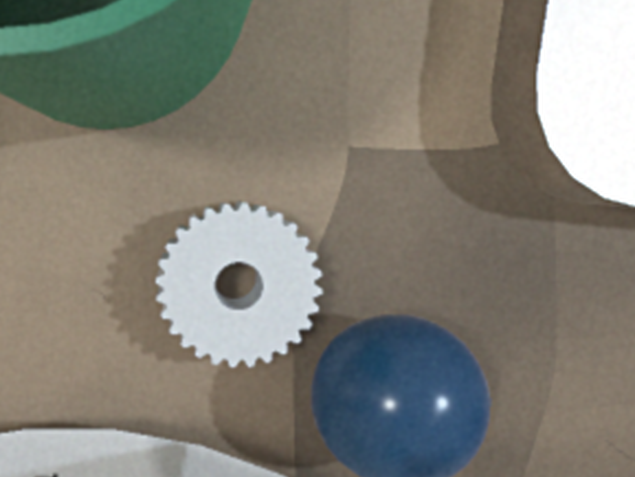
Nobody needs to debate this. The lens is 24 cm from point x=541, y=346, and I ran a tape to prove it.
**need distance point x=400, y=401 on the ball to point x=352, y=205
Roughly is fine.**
7 cm

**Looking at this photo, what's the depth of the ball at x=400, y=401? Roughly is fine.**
18 cm

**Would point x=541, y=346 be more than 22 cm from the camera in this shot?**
yes

